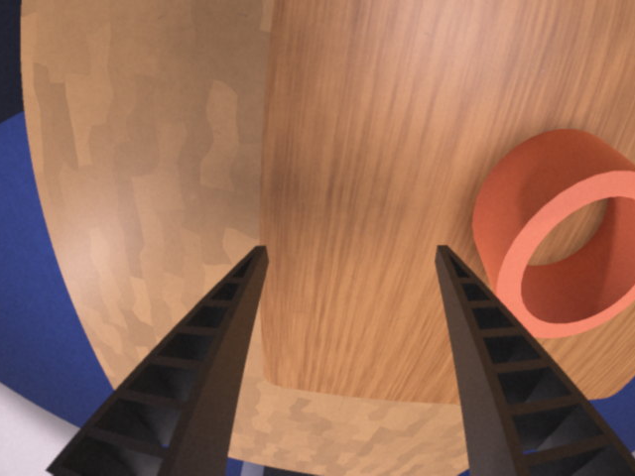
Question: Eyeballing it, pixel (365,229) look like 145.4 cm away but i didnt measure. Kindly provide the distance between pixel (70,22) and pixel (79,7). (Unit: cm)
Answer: About 1 cm.

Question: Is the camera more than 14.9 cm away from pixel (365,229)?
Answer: Yes.

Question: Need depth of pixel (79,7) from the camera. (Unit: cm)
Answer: About 12.8 cm.

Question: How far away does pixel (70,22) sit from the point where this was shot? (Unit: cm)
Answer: About 13.3 cm.

